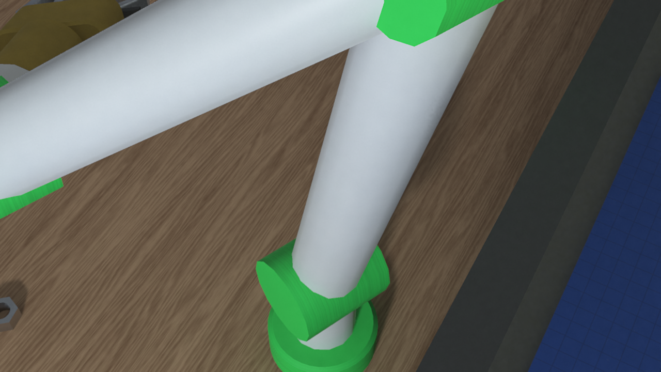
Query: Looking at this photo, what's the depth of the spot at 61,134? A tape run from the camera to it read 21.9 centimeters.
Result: 21.9 centimeters
